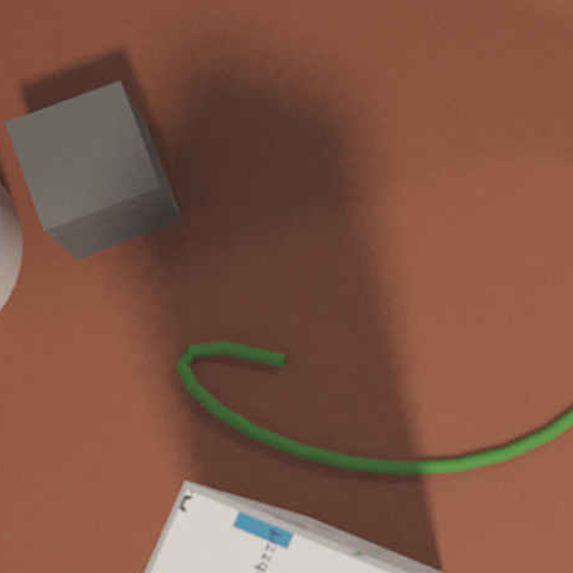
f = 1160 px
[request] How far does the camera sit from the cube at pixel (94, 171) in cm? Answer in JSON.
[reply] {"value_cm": 29.5}
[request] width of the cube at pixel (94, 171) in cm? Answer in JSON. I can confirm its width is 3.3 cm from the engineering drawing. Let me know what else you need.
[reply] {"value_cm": 3.3}
